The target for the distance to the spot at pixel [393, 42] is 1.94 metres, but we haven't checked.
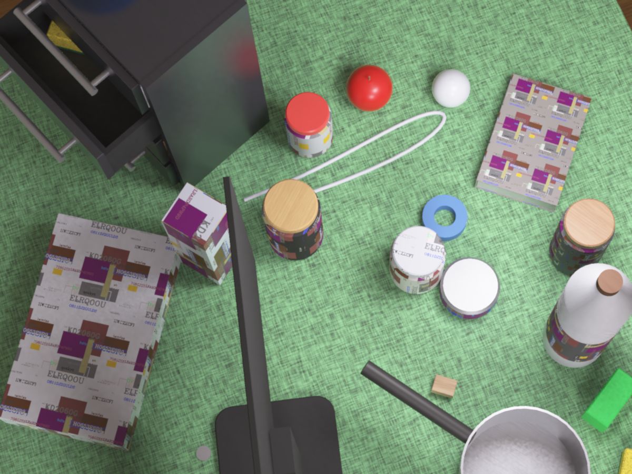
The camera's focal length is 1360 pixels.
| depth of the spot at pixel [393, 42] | 2.07 metres. |
